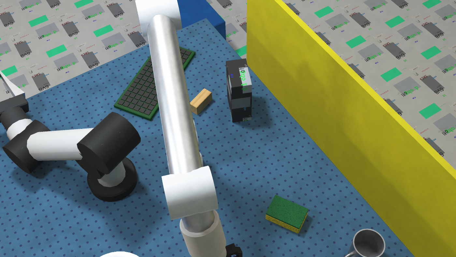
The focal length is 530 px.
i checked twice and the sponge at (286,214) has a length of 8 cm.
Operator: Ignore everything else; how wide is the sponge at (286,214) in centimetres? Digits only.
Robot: 6
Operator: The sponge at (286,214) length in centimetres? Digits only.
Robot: 8
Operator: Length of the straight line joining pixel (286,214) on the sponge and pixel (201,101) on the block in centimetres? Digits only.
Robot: 36
